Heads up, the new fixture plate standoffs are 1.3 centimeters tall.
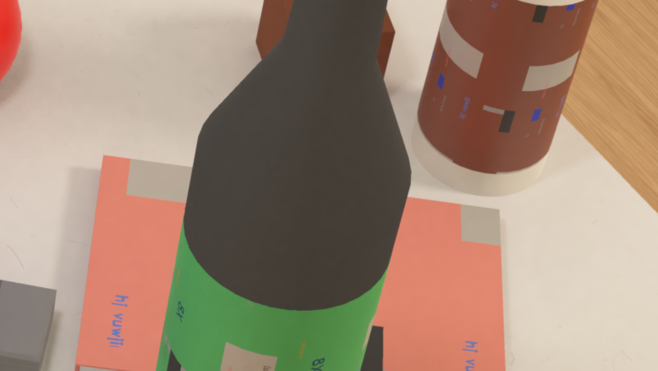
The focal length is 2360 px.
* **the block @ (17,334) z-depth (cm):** 96.4
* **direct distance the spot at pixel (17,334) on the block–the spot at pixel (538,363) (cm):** 22.8
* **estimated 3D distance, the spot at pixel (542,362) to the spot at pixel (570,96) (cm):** 127.7
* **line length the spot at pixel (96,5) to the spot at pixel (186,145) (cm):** 10.1
